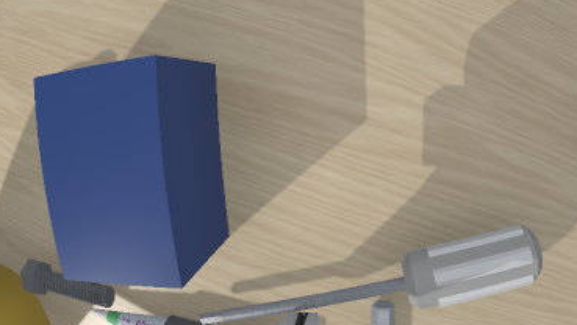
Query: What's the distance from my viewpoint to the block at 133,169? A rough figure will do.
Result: Estimated at 12cm.
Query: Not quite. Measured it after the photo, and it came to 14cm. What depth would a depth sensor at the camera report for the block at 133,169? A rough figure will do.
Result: That's 14cm.
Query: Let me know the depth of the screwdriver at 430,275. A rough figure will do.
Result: Depth: 16cm.
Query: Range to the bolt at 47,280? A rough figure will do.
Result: That's 21cm.
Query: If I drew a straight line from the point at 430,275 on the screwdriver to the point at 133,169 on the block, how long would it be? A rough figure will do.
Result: I get 12cm.
